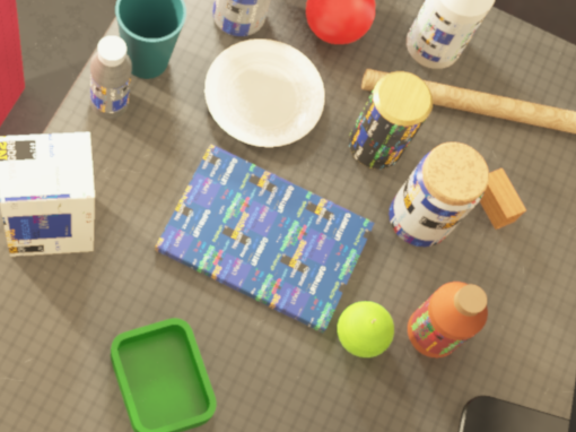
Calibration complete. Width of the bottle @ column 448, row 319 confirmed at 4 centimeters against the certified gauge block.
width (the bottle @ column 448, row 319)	4 centimeters
